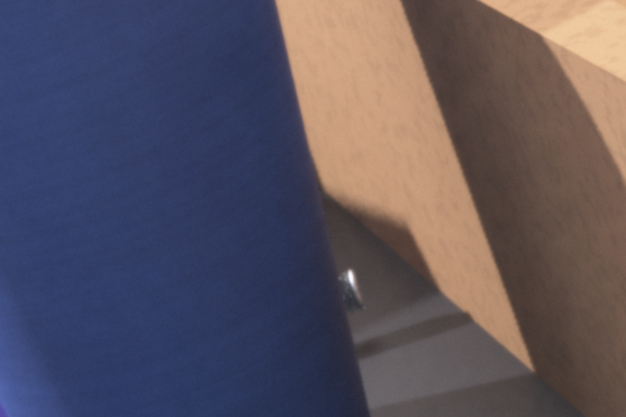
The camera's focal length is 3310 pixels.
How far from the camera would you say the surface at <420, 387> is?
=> 0.56 meters
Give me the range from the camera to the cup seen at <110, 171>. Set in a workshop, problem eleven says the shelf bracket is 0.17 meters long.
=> 0.49 meters
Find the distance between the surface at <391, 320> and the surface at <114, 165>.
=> 0.12 meters
